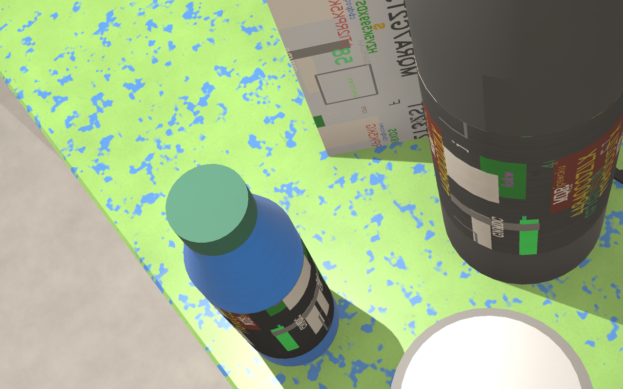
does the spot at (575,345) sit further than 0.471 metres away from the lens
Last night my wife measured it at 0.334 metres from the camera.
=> no
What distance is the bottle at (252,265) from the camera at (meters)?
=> 0.271 metres.
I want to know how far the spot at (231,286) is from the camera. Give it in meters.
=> 0.275 metres.
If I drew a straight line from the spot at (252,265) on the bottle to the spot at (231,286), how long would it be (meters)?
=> I get 0.01 metres.
